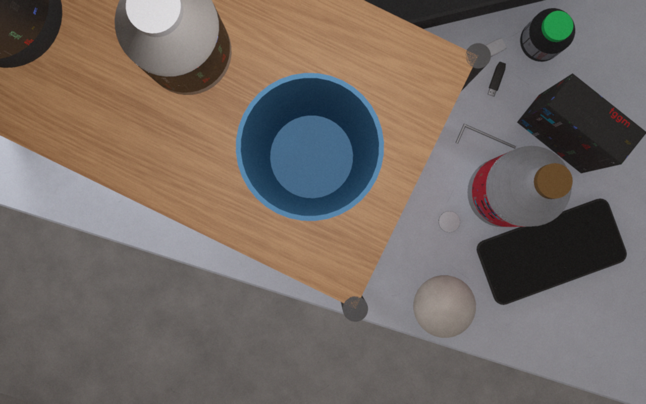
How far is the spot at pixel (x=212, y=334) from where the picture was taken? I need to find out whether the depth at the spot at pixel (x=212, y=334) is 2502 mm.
About 2033 mm.
